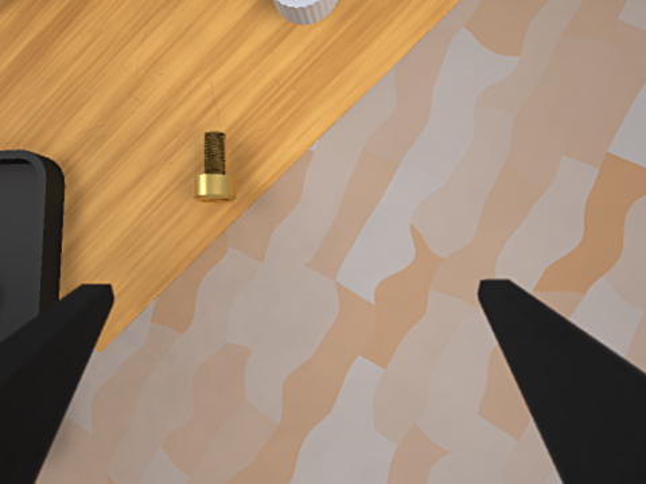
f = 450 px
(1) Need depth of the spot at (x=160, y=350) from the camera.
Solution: Estimated at 24.7 cm.
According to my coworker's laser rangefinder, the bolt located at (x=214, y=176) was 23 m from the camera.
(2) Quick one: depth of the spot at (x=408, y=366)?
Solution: Around 22.7 cm.
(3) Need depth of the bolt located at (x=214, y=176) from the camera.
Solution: It looks closer to 22.6 cm, so I'd double-check that 23 m.
